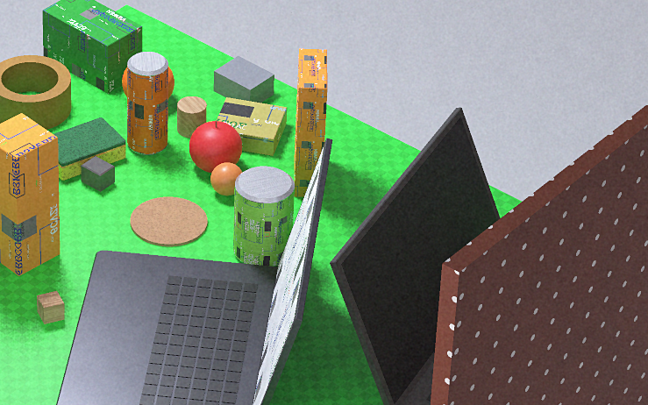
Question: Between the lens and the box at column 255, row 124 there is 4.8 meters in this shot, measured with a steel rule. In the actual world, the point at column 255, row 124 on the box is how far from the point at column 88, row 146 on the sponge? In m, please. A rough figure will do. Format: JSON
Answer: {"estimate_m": 0.3}

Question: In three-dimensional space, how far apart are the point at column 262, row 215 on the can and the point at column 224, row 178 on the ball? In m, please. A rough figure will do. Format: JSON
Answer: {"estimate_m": 0.2}

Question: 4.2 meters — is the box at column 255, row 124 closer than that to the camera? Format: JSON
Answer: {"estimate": false}

